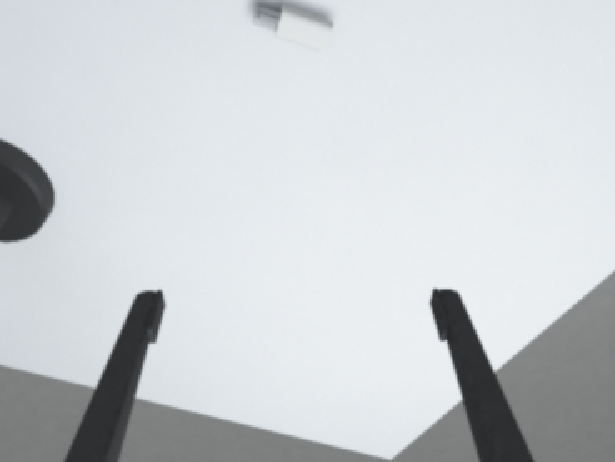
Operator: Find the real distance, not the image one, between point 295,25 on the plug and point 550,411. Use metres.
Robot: 2.423 m
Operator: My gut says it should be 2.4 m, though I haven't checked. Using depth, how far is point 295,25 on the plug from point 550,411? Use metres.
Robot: 2.423 m
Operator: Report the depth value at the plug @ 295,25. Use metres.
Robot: 0.292 m
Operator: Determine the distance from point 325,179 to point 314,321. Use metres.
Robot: 0.166 m
